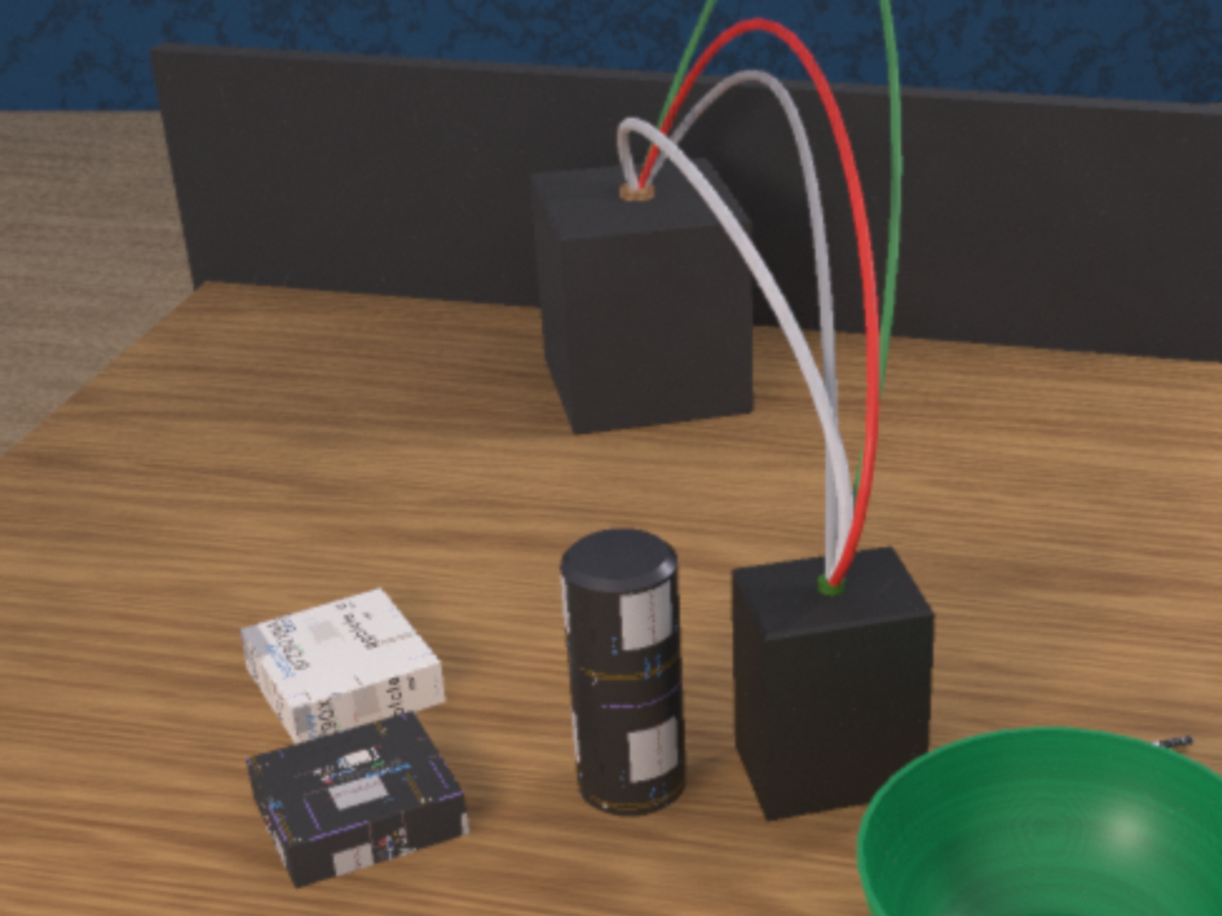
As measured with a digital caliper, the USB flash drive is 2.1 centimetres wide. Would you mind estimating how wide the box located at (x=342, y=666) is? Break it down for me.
Distance from the camera: about 95.7 cm
Opposite edges: (261, 689), (423, 642)
Span in the image = sqrt((423 - 261)^2 + (689 - 642)^2) = 169 px
Focal length: about 1860 px
Actual span = distance from the camera * span in the image / focal length = 95.7 * 169 / 1860 = 8.7 cm
